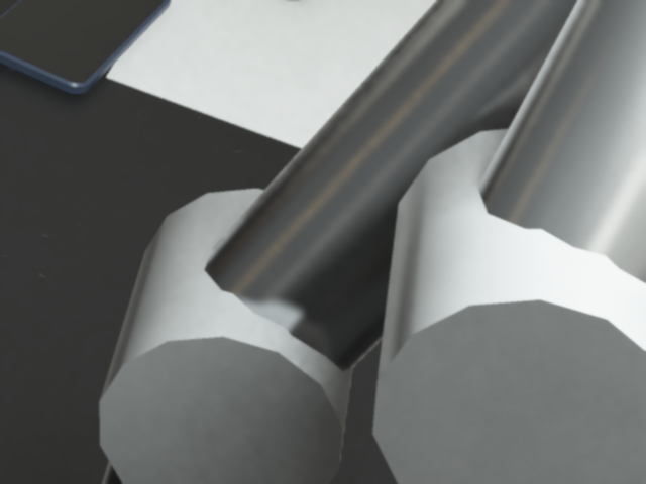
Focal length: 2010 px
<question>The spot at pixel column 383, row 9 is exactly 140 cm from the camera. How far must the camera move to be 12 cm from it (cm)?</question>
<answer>It works out to 128 cm.</answer>
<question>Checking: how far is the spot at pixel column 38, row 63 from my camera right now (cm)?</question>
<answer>The camera is 120 cm from the spot at pixel column 38, row 63.</answer>
